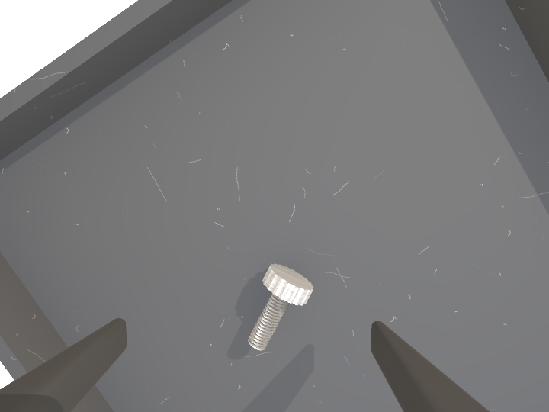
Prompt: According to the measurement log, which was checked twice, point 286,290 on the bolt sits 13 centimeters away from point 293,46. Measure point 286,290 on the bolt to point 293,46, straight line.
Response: 13 centimeters

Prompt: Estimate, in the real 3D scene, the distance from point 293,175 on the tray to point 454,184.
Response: about 9 centimeters

